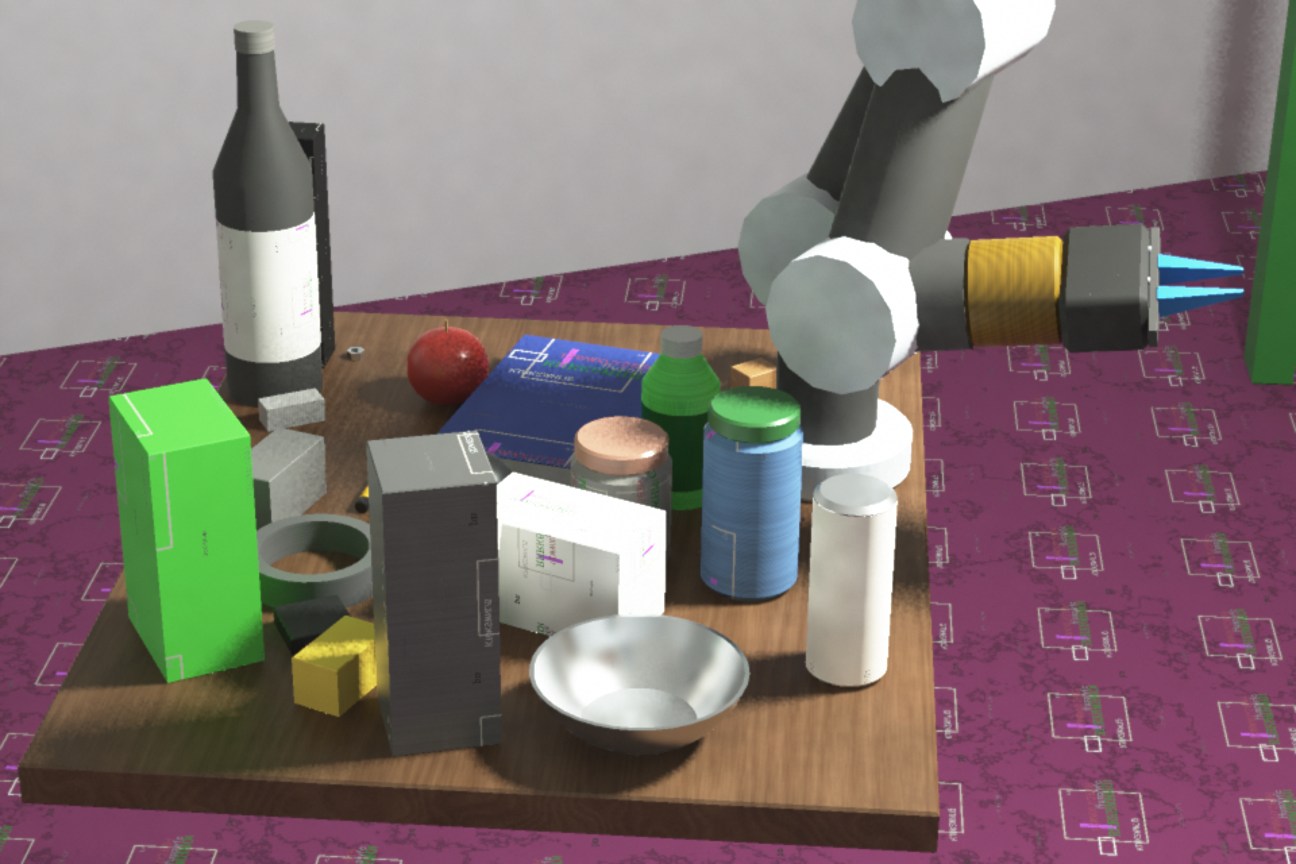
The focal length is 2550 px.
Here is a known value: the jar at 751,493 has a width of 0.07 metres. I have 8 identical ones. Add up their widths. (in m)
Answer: 0.56 metres
